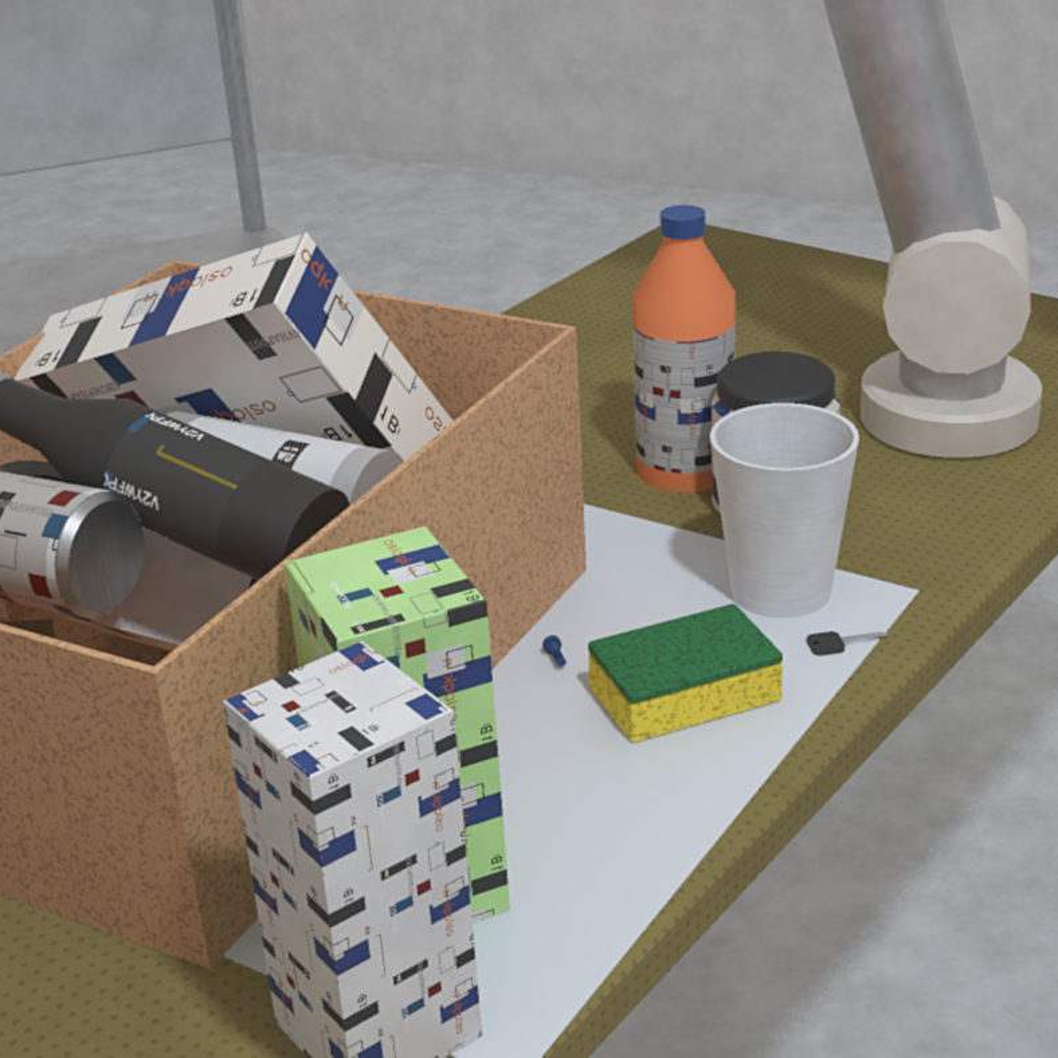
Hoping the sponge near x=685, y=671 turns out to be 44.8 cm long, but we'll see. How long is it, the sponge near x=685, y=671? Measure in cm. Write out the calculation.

Distance from the camera ≈ 103.2 cm
Opposite edges: (596, 695), (777, 647)
Apparent size = √((777 - 596)² + (695 - 647)²) = 187 px
Focal length ≈ 1830 px
Physical size = distance from the camera × apparent size / focal length = 103.2 × 187 / 1830 = 10.5 cm
